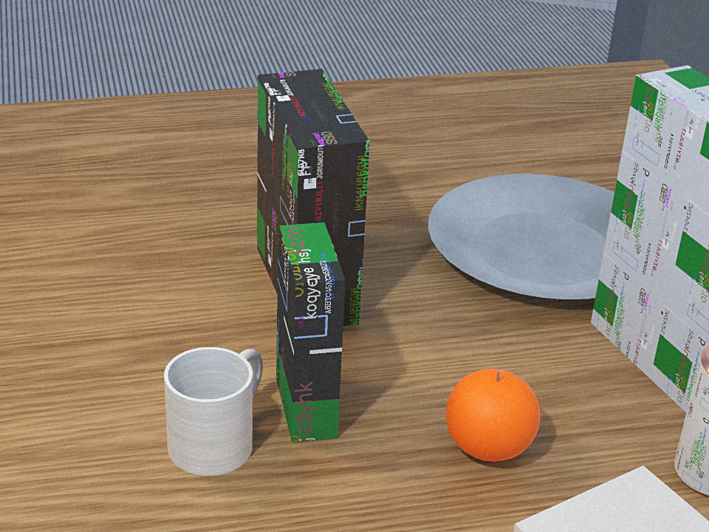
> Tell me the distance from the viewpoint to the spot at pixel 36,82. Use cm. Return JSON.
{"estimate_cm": 310.9}
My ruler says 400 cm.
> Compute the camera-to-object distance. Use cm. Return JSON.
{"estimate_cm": 400}
